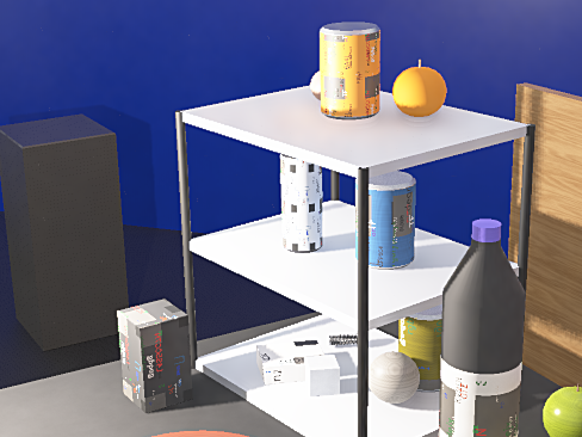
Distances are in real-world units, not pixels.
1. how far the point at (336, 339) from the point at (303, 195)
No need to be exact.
0.3 meters
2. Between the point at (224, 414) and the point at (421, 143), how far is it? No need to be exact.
0.4 meters
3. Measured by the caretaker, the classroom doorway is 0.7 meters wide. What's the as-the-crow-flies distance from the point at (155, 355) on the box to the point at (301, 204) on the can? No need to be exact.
0.3 meters
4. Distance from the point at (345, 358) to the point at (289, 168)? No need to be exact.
0.3 meters
